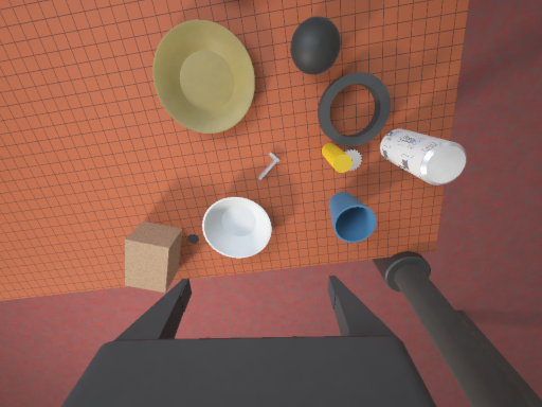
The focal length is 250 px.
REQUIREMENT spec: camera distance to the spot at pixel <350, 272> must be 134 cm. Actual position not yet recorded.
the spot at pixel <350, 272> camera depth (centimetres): 153
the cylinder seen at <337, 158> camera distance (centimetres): 34
